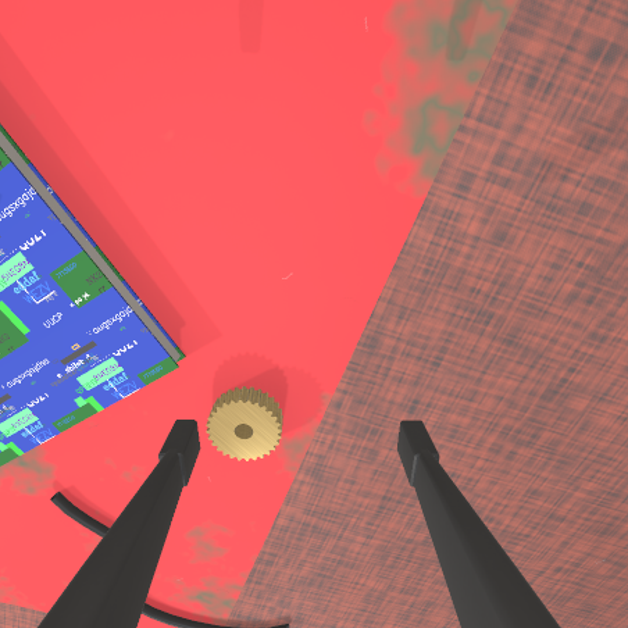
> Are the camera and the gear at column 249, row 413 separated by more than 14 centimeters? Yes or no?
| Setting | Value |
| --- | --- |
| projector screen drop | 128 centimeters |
yes
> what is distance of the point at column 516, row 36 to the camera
about 12 centimeters
